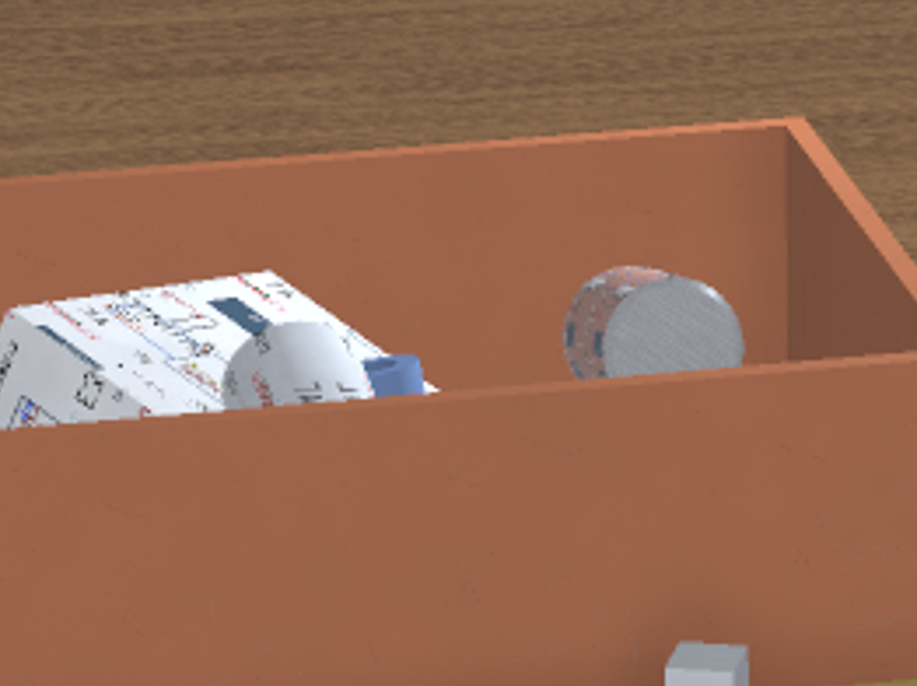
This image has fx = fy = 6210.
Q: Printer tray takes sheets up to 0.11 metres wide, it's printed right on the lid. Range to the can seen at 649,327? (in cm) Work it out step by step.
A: Real size ≈ 5.4 cm
Endpoints: (646, 268), (655, 373)
Size in pixels = √((655 − 646)² + (373 − 268)²) = 105 px
Distance from the camera = focal length × real size / size in pixels = 6210 × 5.4 / 105 = 319.4 cm
